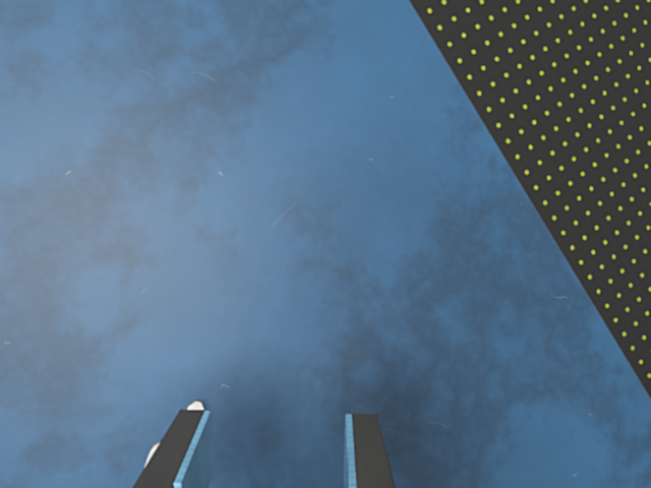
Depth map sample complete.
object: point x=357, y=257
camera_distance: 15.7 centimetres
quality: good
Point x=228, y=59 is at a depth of 14.9 centimetres.
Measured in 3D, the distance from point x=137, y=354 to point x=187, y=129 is 8 centimetres.
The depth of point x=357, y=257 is 15.7 centimetres.
